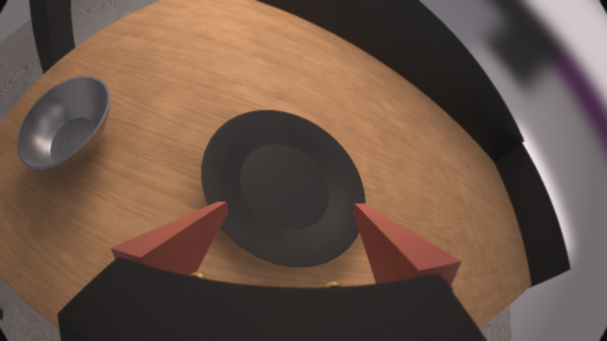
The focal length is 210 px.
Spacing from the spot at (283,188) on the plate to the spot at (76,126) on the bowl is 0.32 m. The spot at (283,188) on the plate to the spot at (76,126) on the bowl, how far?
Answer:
0.32 m
